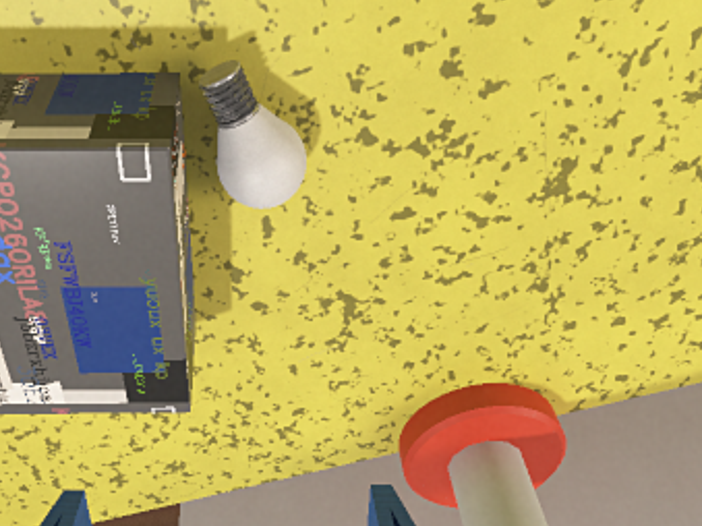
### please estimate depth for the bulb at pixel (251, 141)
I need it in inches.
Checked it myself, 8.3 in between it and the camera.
It's 8.3 in, as stated.

